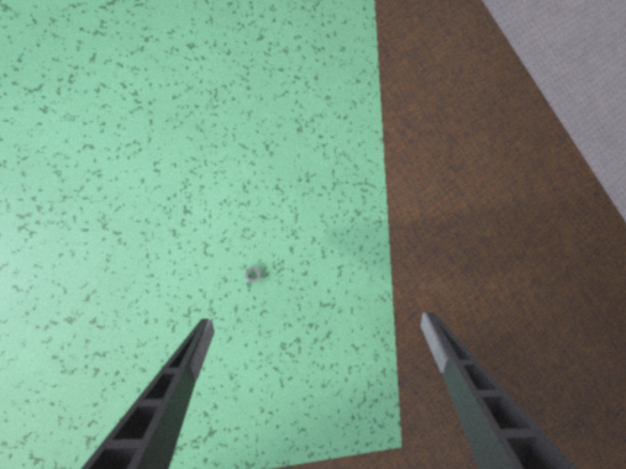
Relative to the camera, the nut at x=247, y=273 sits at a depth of 207 mm.
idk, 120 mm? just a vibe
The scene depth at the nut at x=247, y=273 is 207 mm.
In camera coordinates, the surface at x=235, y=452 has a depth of 195 mm.
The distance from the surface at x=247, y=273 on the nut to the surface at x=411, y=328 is 129 mm.
